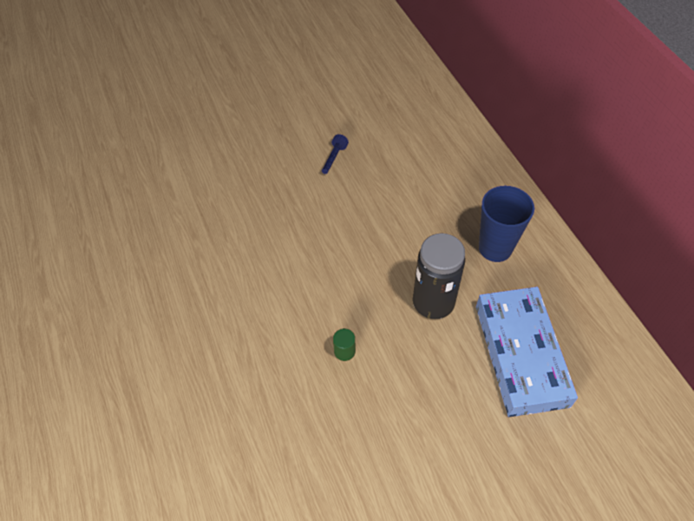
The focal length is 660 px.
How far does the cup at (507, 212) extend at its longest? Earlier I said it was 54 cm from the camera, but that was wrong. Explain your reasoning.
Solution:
Depth: about 99.7 cm
Edges: (504, 259), (509, 186)
Size in pixels = sqrt((509 - 504)^2 + (259 - 186)^2) = 73 px
Real size = depth * size in pixels / focal length = 99.7 * 73 / 660 = 11.0 cm
